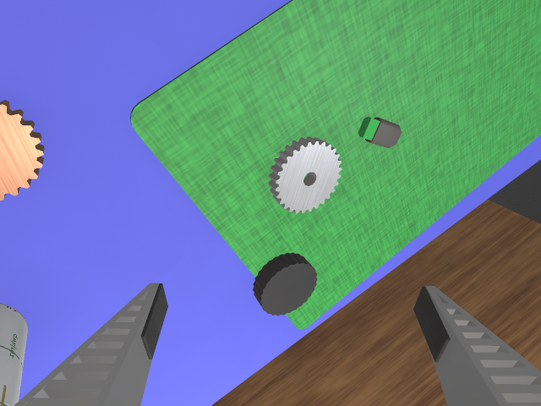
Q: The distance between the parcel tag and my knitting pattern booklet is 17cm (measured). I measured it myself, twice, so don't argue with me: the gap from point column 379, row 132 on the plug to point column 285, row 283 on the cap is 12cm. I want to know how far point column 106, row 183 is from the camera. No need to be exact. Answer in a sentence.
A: Measured from the camera, point column 106, row 183 is 17cm away.
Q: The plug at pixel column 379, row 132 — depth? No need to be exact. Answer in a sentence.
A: The camera sees the plug at pixel column 379, row 132 at a depth of 22cm.
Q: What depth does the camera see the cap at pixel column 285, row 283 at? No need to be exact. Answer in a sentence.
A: The z-distance from the camera to the cap at pixel column 285, row 283 is 24cm.
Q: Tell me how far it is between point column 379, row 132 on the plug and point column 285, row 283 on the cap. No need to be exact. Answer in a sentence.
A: The direct distance between point column 379, row 132 on the plug and point column 285, row 283 on the cap works out to 12cm.
